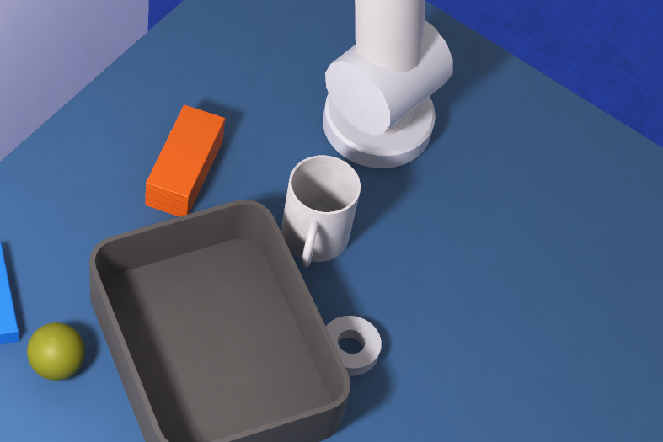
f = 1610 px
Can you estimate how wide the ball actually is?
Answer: 0.06 metres.
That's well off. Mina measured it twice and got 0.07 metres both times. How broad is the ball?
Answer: 0.07 metres.
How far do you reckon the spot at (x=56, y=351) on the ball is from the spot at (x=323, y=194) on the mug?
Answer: 0.44 metres.
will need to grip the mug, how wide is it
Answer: 0.09 metres.
